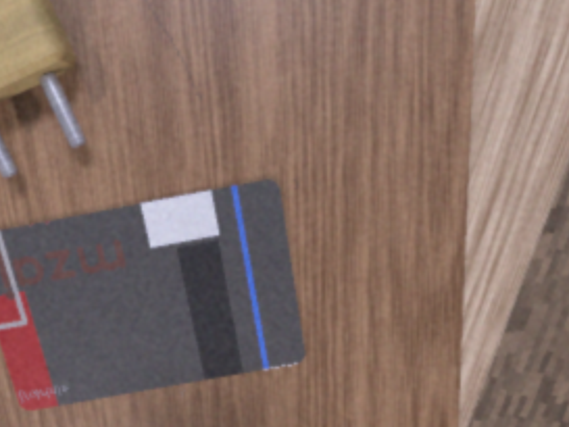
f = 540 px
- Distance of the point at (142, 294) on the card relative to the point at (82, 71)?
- 6 cm.
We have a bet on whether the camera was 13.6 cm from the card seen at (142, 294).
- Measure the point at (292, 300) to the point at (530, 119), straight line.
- 7.8 cm.
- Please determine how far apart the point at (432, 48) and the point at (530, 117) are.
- 3.2 cm.
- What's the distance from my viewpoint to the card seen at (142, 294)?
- 14.5 cm.
